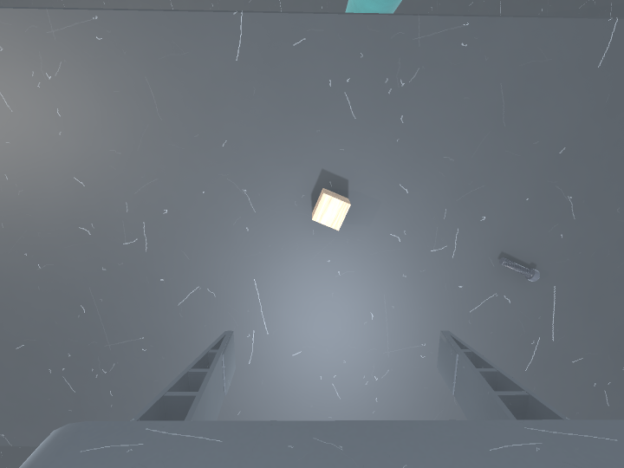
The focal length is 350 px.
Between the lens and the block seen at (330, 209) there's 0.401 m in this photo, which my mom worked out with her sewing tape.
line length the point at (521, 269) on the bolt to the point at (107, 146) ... 0.53 m
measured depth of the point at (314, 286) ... 0.468 m
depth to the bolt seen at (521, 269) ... 0.443 m
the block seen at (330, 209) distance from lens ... 0.401 m
